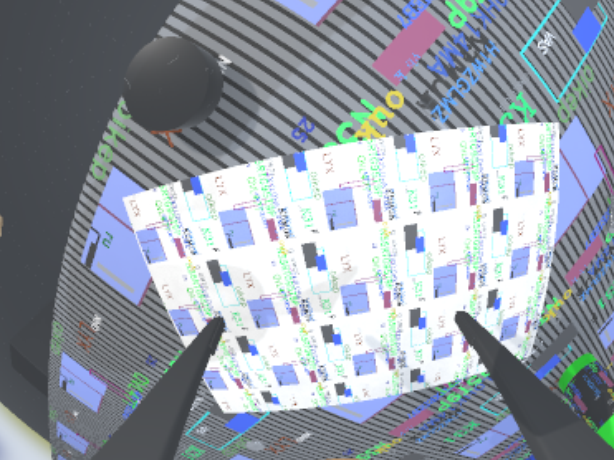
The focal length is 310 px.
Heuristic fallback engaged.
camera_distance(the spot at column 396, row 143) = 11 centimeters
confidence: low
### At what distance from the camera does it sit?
The depth of the spot at column 396, row 143 is 16.3 centimeters.

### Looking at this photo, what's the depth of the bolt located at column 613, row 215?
Seen from the camera, the bolt located at column 613, row 215 lies at a depth of 16.3 centimeters.

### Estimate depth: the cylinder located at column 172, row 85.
Relative to the camera, the cylinder located at column 172, row 85 sits at a depth of 13 centimeters.

